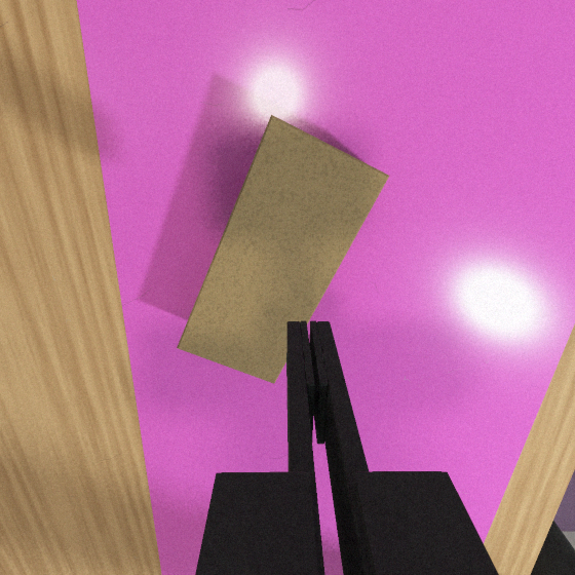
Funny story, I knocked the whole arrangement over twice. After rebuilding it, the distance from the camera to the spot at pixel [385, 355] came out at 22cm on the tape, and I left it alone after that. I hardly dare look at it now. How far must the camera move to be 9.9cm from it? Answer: 12.1cm
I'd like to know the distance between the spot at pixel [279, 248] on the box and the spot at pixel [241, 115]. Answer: roughly 6.5cm
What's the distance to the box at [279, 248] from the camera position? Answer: roughly 16.1cm
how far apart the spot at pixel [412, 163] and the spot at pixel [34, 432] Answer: roughly 28.7cm
